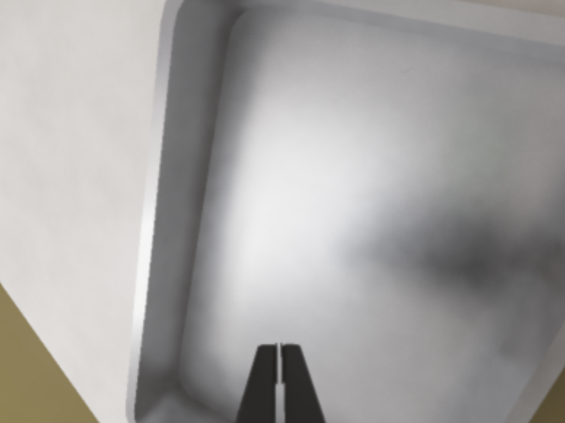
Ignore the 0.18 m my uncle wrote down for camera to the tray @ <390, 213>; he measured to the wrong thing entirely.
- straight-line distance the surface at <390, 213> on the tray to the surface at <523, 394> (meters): 0.075
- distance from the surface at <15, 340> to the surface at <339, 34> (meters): 0.321
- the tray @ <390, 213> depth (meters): 0.165
